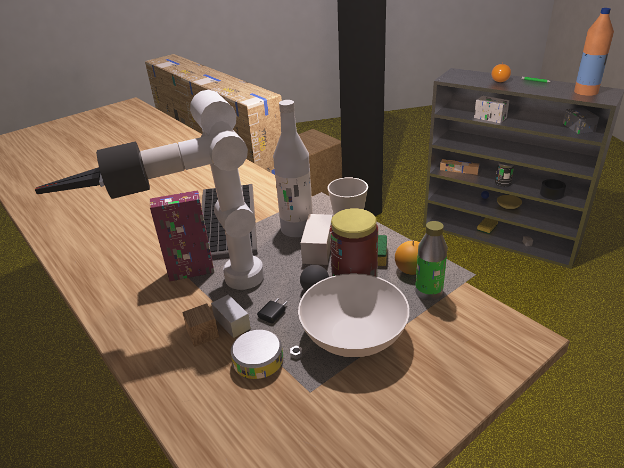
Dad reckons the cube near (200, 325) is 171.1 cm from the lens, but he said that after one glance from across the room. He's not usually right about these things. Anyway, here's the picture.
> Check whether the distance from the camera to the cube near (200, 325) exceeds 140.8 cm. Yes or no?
No
